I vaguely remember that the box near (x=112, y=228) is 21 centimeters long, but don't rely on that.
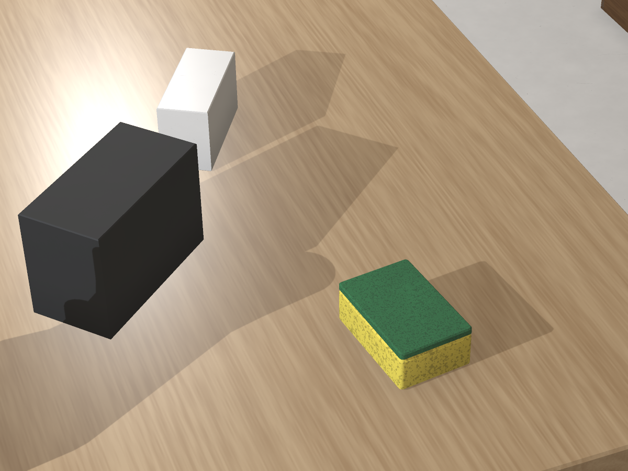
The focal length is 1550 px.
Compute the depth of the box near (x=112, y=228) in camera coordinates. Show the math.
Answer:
Actual size: about 16.7 cm
Endpoints: (33, 310), (189, 142)
Apparent size = sqrt((189 - 33)^2 + (310 - 142)^2) = 229 px
Distance from the camera = focal length * actual size / apparent size = 1550 * 16.7 / 229 = 113.0 cm
